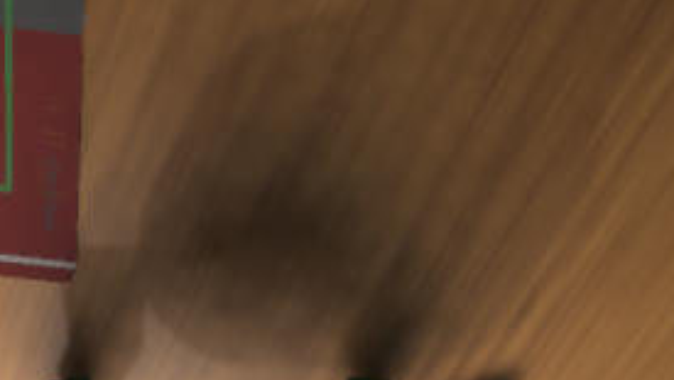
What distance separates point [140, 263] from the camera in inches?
5.5 in
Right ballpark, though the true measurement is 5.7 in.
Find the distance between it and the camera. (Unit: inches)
5.7 in
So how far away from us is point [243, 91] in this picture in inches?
5.5 in
